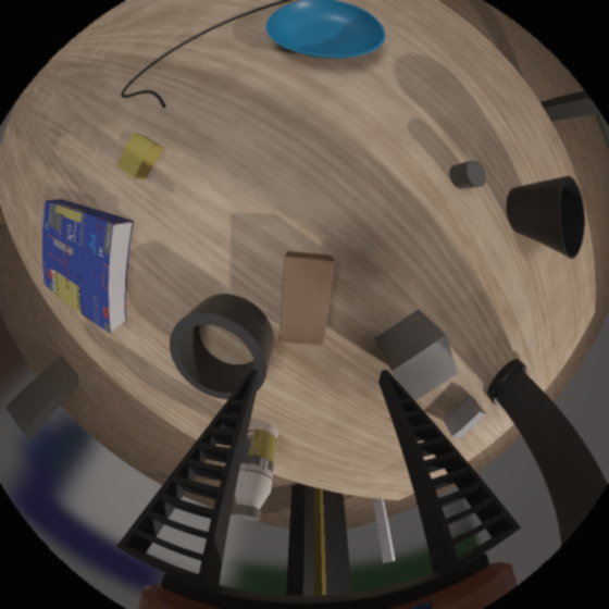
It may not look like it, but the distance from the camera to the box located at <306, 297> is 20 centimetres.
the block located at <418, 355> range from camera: 18.7 centimetres.
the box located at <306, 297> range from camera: 20 centimetres.
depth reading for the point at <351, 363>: 26.8 centimetres.
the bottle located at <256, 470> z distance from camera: 23 centimetres.
